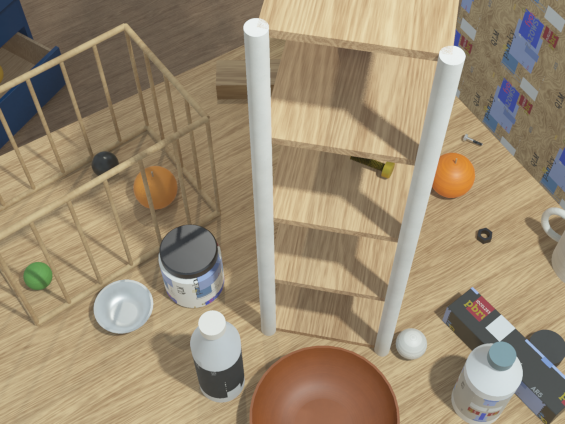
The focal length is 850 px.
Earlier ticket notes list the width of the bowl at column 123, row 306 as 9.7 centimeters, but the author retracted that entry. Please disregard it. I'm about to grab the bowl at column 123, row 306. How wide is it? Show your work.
Depth ≈ 112.3 cm
Edges: (93, 306), (152, 306)
Apparent size = 152 - 93 = 59 px
Actual size = depth · apparent size / focal length = 112.3 · 59 / 850 = 7.8 cm
